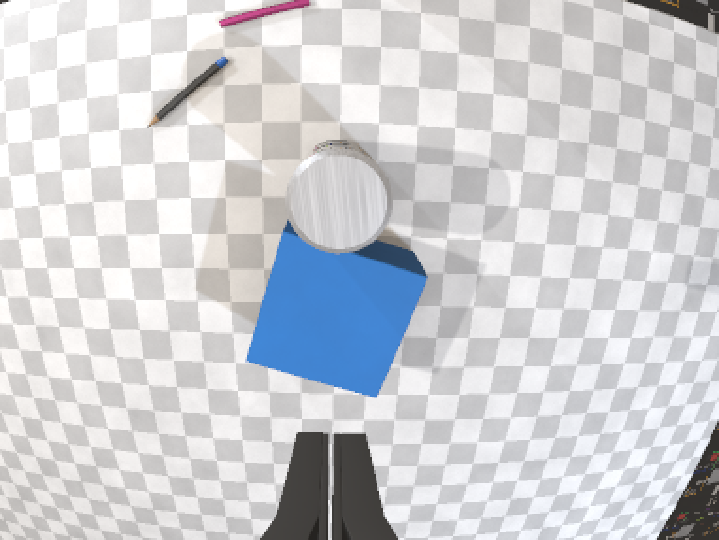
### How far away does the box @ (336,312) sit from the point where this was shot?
Around 14.4 in.

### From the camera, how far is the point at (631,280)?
Around 17.5 in.

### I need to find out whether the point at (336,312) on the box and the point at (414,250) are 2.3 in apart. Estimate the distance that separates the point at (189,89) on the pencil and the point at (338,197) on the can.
Around 7.3 in.

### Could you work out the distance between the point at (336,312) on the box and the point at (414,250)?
Around 4 in.

